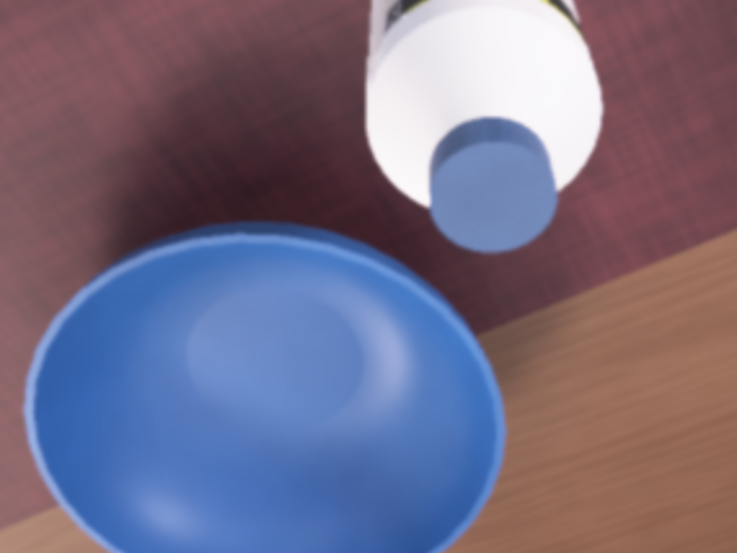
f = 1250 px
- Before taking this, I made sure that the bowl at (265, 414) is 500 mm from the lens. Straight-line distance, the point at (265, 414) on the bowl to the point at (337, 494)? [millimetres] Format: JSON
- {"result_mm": 44}
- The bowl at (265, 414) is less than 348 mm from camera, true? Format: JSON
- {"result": false}
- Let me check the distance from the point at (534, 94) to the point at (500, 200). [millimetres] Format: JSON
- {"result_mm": 30}
